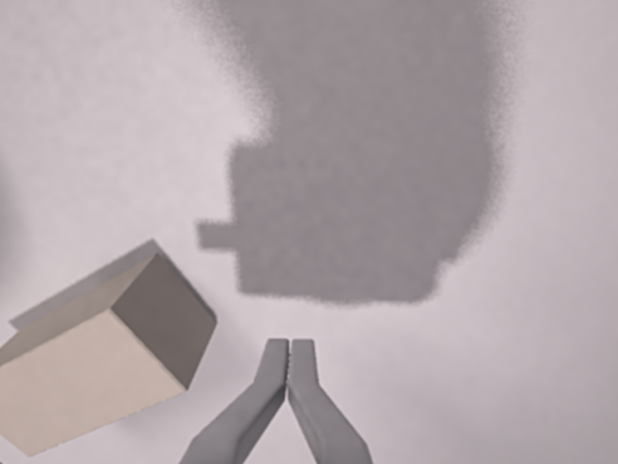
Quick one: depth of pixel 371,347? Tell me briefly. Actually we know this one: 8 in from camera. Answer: The distance from the camera to pixel 371,347 is 8 in.
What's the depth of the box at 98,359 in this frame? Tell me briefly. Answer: The camera depth at the box at 98,359 is 6.3 in.
